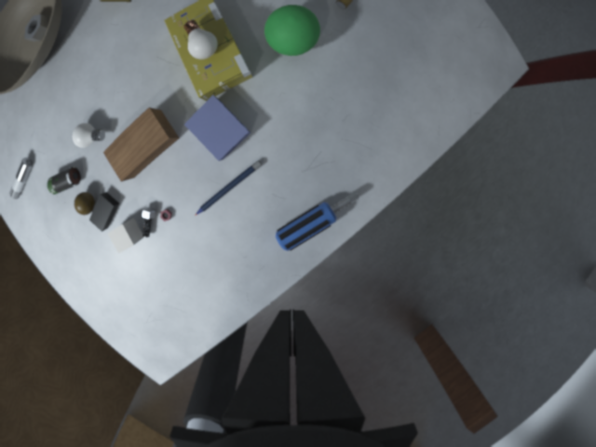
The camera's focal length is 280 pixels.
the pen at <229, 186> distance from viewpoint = 297 mm
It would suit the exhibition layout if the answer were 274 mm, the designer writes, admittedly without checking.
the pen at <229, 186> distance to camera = 297 mm
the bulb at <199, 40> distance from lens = 205 mm
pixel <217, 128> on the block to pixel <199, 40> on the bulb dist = 93 mm
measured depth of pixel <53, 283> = 331 mm
